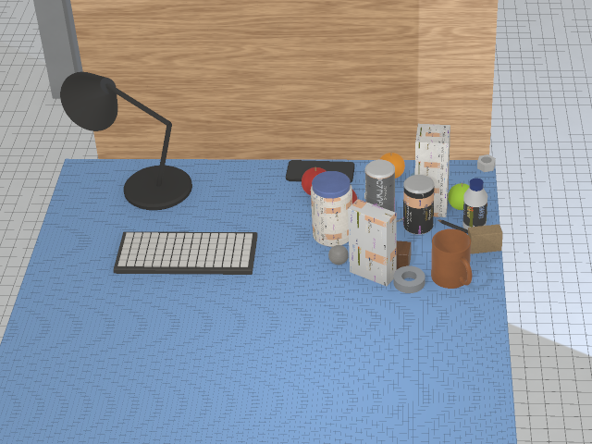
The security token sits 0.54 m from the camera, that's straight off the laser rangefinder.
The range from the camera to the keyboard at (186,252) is 2.85 m.
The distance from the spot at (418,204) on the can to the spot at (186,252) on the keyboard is 0.51 m.
